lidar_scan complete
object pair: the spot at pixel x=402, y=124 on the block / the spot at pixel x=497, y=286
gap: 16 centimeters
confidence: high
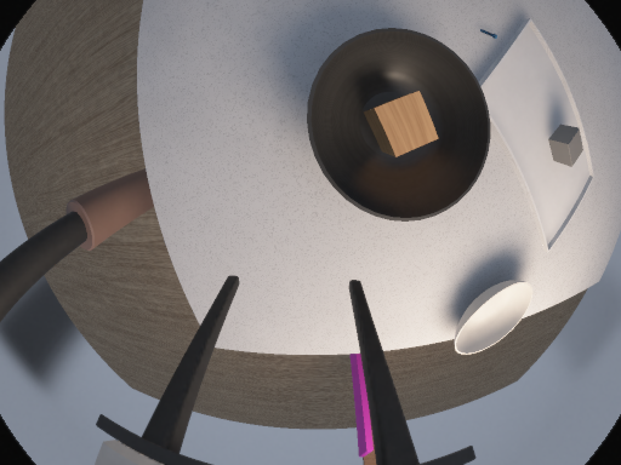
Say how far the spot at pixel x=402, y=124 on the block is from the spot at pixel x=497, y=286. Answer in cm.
16 cm
